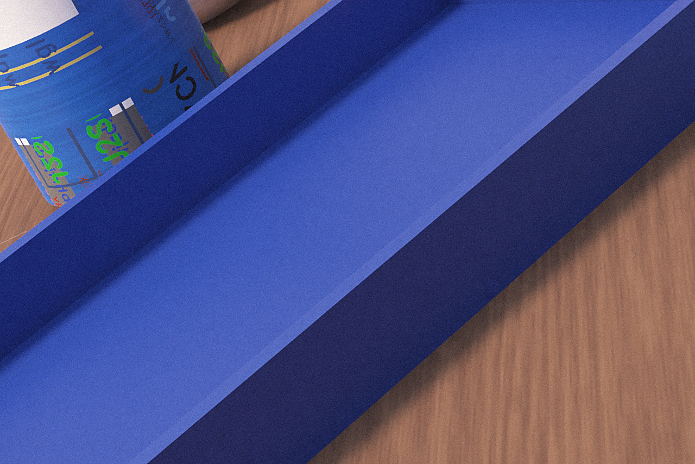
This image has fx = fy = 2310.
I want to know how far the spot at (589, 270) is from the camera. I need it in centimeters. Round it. Maybe 60 cm.
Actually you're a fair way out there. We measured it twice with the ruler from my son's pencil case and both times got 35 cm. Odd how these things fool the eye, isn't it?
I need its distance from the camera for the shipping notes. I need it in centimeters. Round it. No need to estimate: it's 35 cm.
